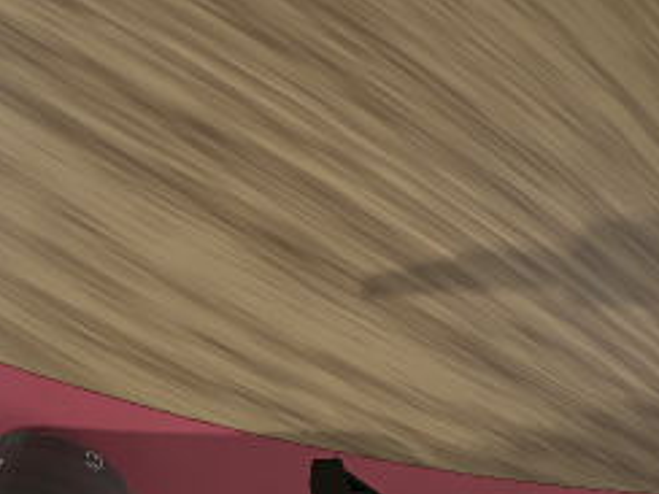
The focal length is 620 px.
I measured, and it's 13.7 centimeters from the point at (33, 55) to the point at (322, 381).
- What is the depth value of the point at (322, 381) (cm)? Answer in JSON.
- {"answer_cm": 20.5}
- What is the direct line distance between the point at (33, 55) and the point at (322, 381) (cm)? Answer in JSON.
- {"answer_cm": 13.7}
